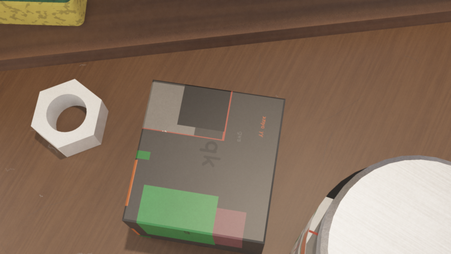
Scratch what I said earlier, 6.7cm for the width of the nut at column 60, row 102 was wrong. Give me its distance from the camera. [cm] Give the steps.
True span ~ 4.0 cm
Edges: (40, 92), (101, 142)
Span in the image = sqrt((101 - 40)**2 + (142 - 92)**2) = 79 px
Focal length ~ 600 px
Depth = focal length * true span / span in the image = 600 * 4.0 / 79 = 30.4 cm
